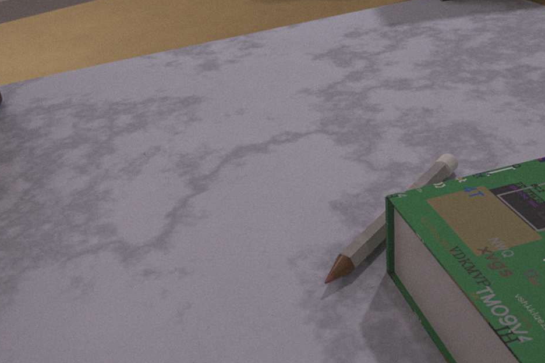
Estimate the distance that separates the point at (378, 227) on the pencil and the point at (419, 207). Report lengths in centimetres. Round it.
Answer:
4 centimetres
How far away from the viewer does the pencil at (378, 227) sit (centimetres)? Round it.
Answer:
21 centimetres
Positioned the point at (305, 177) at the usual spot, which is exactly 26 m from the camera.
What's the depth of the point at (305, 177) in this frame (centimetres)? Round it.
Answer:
That 26 m doesn't fit this picture. I'd estimate 26 centimetres.
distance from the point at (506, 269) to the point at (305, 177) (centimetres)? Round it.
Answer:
12 centimetres
